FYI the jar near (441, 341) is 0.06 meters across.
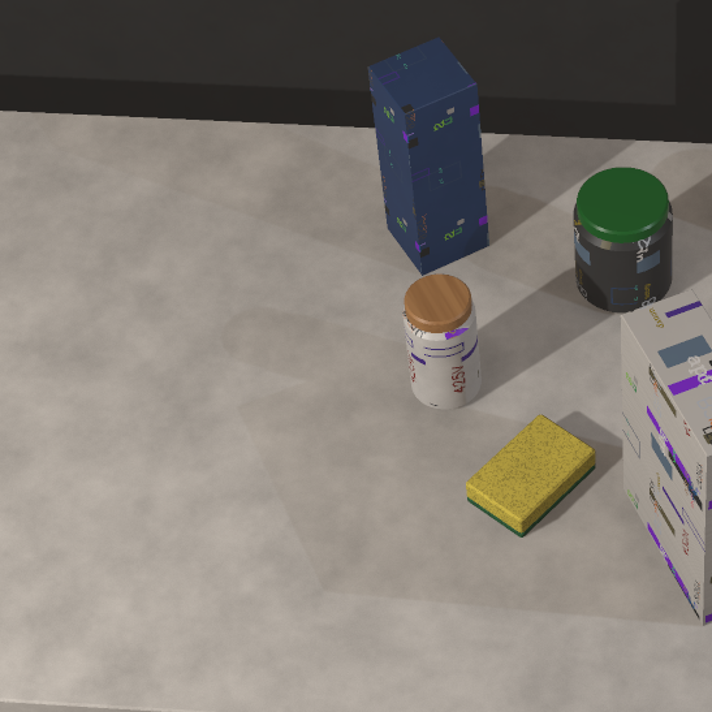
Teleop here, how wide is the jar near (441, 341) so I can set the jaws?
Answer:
0.06 meters
